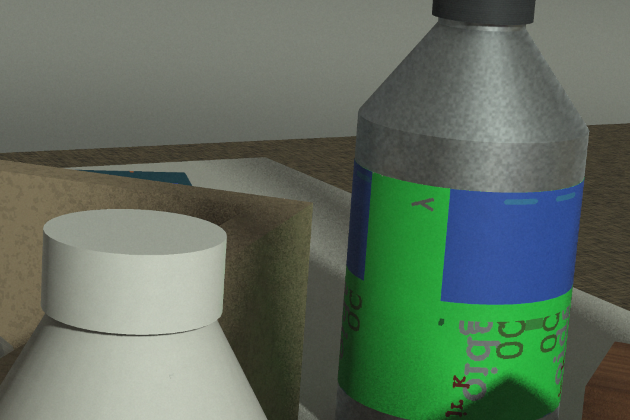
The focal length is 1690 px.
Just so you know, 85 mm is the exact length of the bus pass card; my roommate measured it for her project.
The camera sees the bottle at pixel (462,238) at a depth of 479 mm.
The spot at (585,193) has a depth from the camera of 5137 mm.
